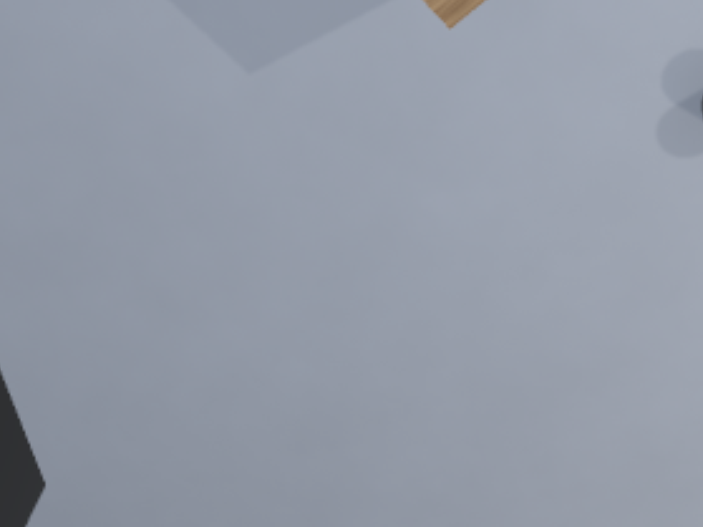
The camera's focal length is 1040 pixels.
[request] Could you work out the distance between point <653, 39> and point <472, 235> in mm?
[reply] 137mm
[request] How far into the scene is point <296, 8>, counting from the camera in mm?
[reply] 474mm
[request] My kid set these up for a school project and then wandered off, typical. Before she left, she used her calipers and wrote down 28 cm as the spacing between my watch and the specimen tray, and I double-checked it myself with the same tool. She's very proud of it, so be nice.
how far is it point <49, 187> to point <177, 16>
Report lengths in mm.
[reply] 124mm
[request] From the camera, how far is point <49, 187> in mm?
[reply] 553mm
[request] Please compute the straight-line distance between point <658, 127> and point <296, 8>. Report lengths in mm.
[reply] 176mm
